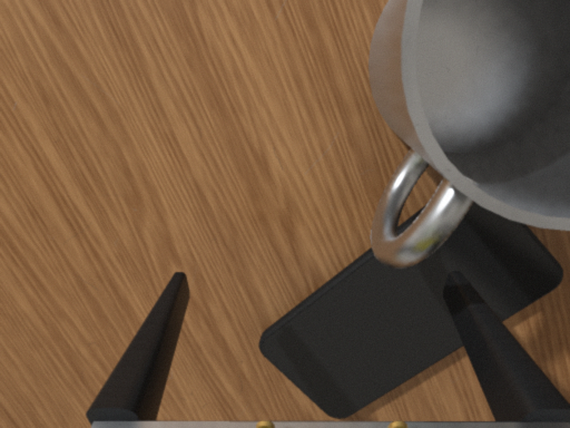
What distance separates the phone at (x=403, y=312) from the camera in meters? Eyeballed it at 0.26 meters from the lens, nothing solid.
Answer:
0.195 meters from the camera.
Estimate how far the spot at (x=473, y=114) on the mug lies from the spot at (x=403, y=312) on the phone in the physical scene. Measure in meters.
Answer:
Just about 0.099 meters.
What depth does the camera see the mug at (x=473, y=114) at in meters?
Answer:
It's about 0.166 meters away.
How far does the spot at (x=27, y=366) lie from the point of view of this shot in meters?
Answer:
The camera is 0.251 meters from the spot at (x=27, y=366).
